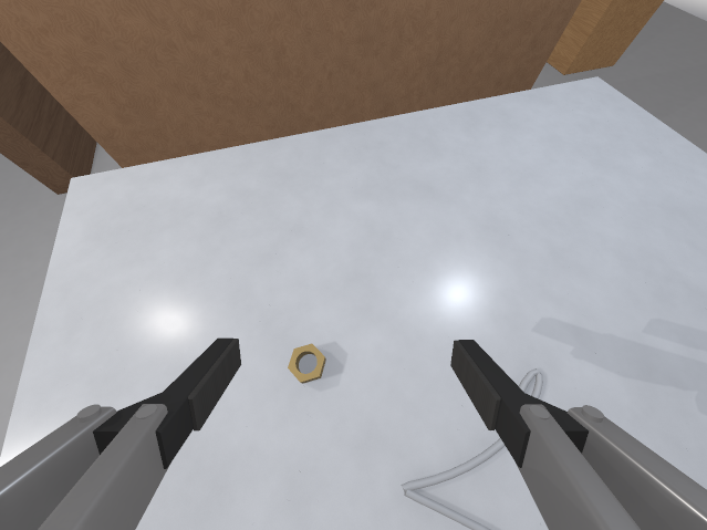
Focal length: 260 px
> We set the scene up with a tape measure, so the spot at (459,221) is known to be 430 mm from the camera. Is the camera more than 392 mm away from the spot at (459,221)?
Yep.
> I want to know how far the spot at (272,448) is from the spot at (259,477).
About 26 mm.
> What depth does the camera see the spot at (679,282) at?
About 381 mm.
